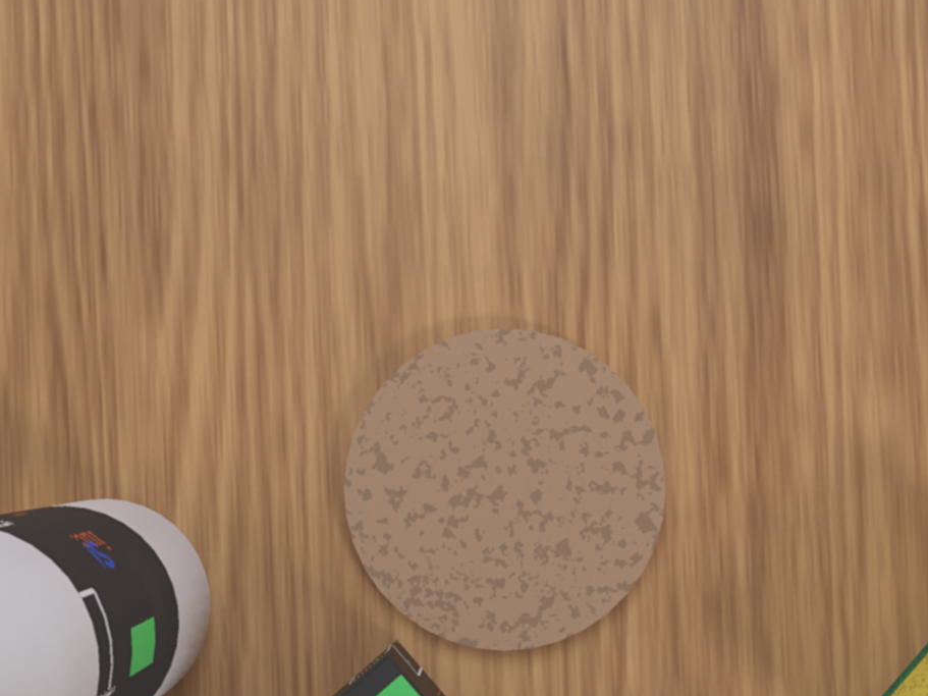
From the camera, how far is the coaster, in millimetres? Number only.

433

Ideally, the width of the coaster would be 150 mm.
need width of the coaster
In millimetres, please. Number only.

89

